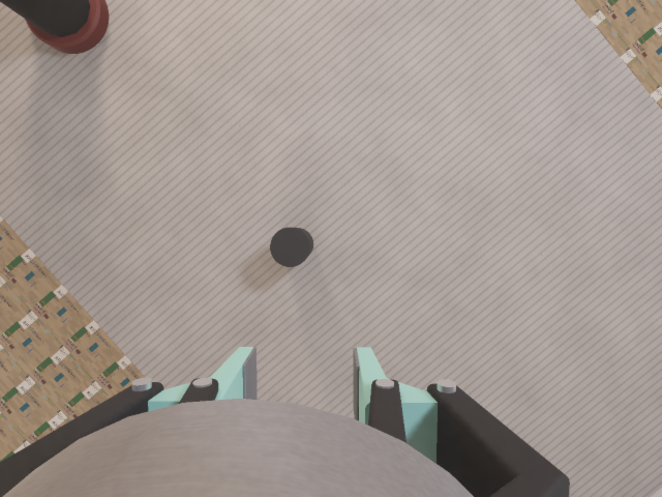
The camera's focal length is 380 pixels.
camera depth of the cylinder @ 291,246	386 mm.
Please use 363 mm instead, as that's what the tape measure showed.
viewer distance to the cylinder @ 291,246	363 mm.
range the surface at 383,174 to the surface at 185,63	258 mm.
